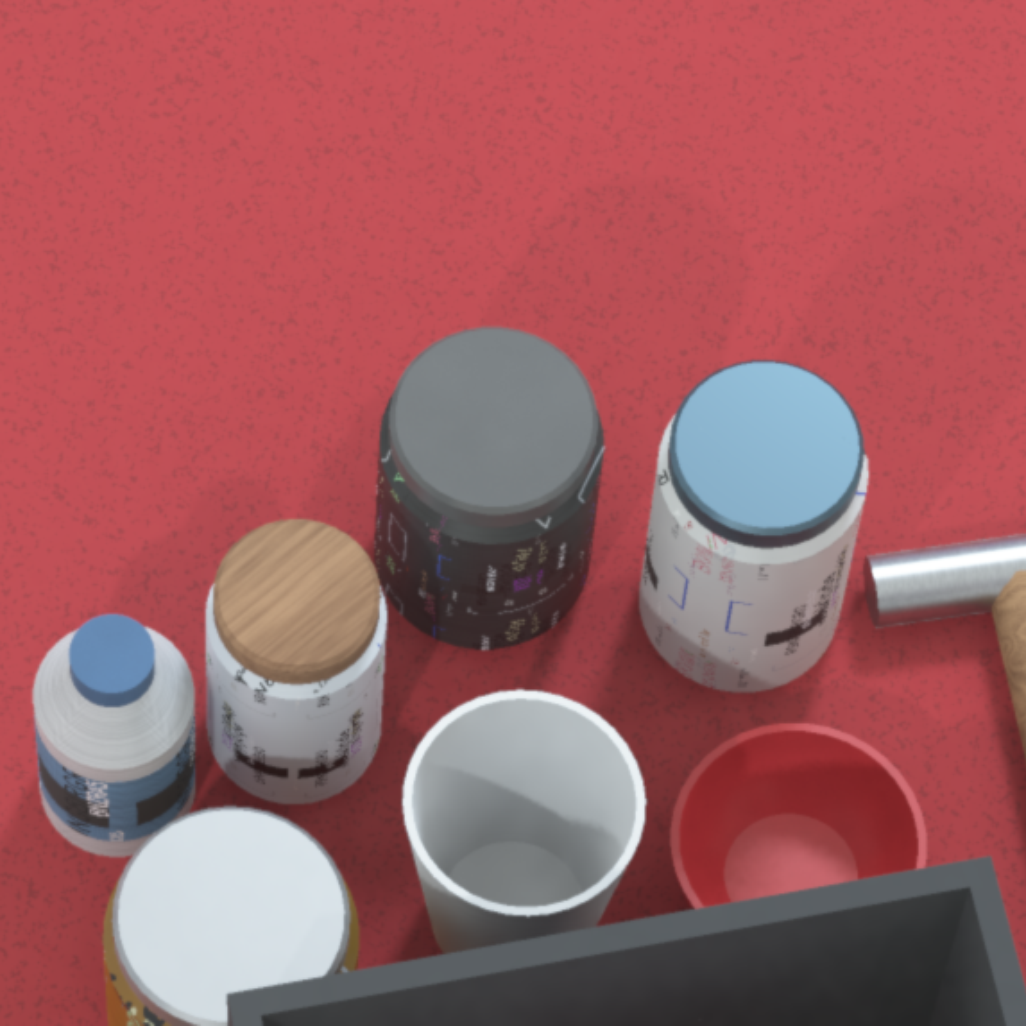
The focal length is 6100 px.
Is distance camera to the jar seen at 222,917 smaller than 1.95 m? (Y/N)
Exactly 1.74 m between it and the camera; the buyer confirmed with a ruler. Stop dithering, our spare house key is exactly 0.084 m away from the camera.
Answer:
Y
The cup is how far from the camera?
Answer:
about 1.82 m
